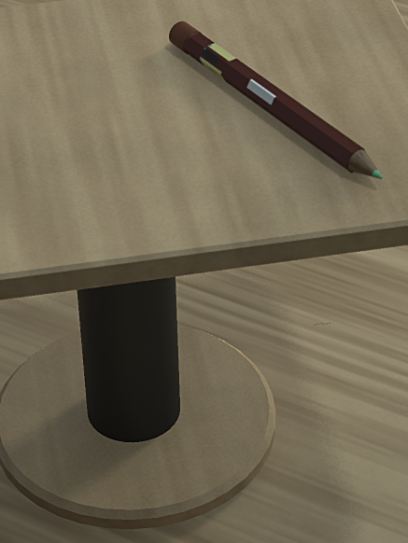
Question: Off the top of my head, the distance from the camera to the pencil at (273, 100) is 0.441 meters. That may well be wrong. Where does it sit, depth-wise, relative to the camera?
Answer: 0.44 meters

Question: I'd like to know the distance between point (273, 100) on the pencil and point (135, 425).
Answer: 0.116 meters

